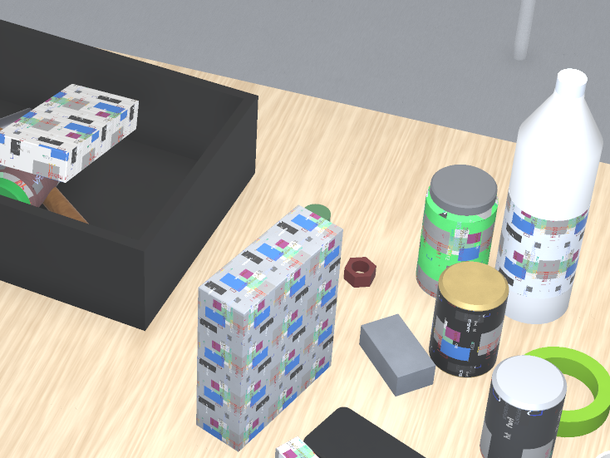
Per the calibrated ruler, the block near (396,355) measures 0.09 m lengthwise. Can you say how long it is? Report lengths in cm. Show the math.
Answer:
Actual size = 9.0 cm, as given
No estimate is needed, so the answer is 9.0 cm.
